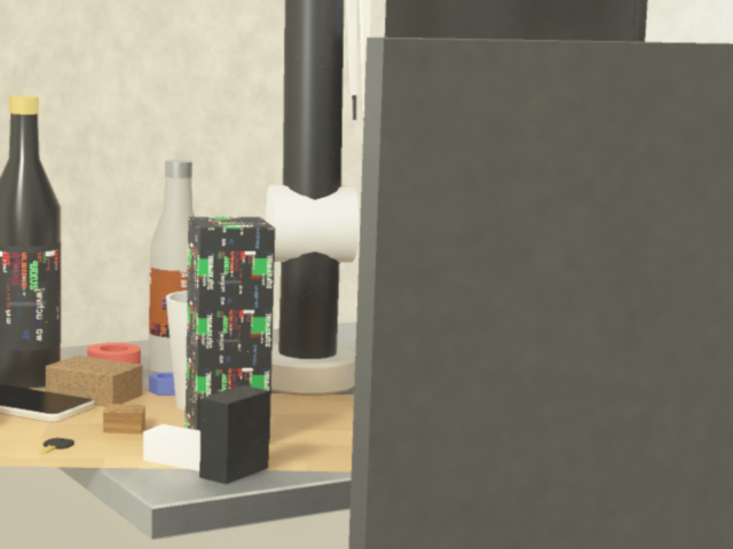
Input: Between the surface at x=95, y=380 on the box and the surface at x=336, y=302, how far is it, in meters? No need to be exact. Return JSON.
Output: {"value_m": 0.3}
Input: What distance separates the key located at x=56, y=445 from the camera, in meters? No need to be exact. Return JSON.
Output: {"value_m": 1.5}
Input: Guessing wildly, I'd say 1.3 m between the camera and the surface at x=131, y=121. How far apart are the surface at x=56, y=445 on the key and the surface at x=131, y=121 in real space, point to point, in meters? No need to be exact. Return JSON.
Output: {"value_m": 3.2}
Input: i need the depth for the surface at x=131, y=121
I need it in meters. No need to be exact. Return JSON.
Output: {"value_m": 4.6}
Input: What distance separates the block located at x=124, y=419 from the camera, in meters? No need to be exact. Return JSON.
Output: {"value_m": 1.5}
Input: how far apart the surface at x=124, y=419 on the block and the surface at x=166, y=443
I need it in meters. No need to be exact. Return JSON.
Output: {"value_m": 0.1}
